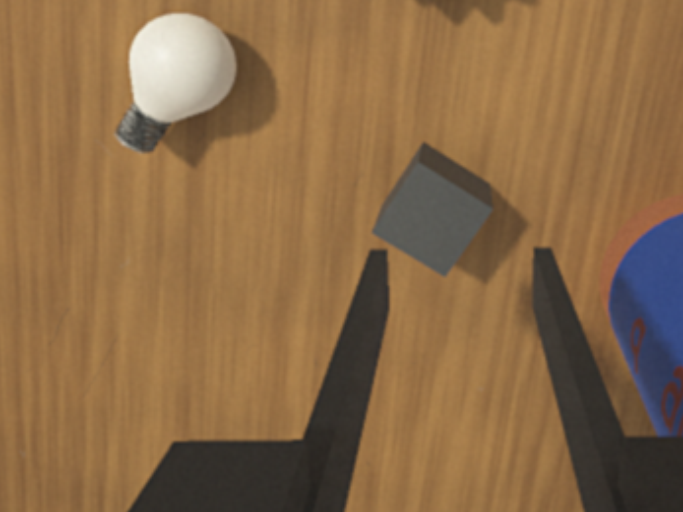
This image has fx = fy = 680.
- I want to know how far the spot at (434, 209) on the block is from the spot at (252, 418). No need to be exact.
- Around 4 inches
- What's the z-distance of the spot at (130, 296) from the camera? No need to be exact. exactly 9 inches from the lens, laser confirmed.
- 9 inches
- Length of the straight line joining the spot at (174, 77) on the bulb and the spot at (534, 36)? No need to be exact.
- Around 4 inches
